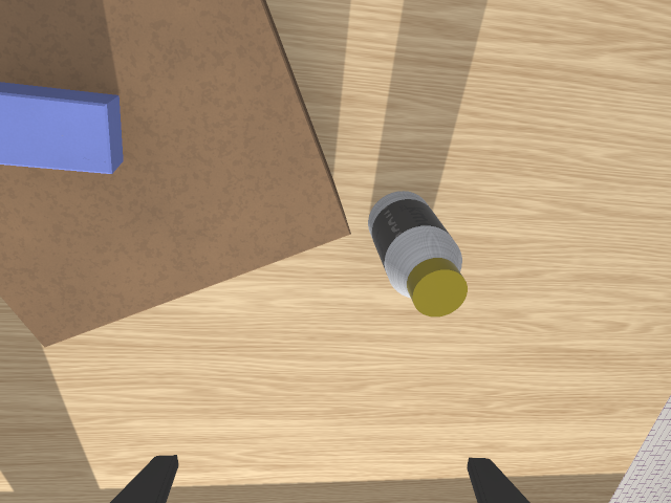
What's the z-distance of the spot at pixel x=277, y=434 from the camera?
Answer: About 42.6 cm.
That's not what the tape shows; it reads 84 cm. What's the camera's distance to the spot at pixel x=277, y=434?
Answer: 84 cm.
